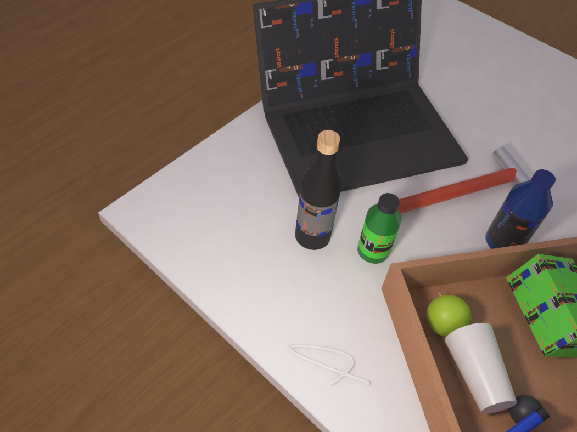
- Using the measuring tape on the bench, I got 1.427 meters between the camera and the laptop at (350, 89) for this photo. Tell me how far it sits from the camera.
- 1.427 meters.
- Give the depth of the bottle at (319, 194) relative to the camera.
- Roughly 1.04 meters.
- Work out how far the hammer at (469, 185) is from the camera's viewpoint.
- Roughly 1.267 meters.
